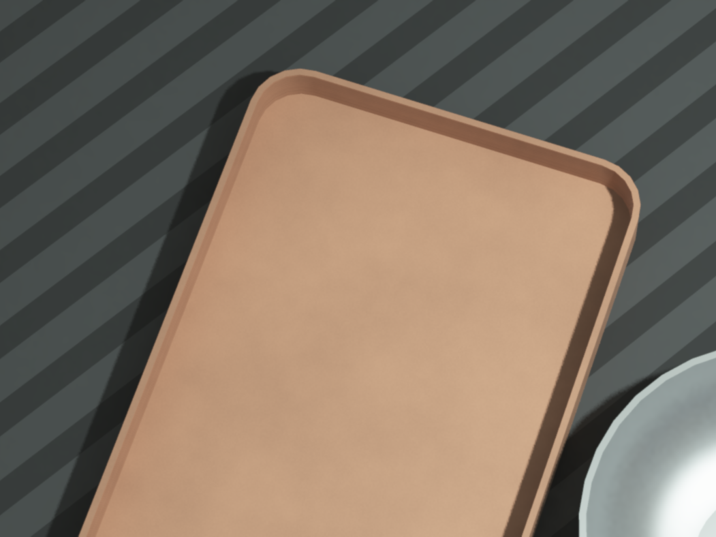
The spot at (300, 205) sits 1.63 m from the camera.
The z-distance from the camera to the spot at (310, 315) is 1.61 m.
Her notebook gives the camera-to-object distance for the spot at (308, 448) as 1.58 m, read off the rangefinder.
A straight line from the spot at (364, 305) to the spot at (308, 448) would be 0.07 m long.
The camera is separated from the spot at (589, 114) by 1.64 m.
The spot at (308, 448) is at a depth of 1.58 m.
